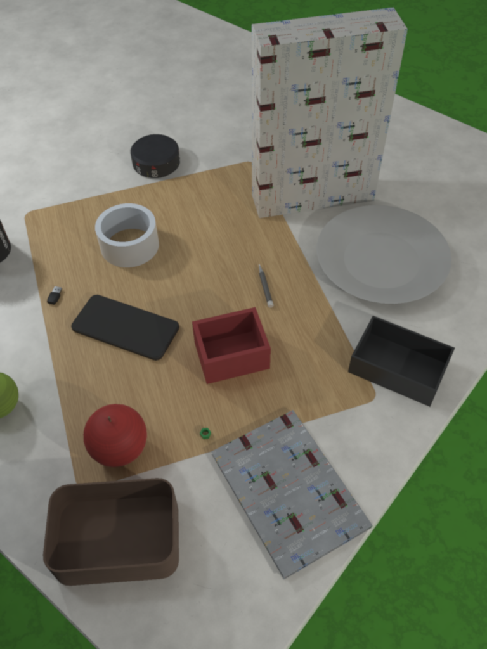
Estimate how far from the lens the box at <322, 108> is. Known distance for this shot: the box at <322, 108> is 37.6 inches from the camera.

37.6 inches

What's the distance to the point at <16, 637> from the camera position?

About 56.8 inches

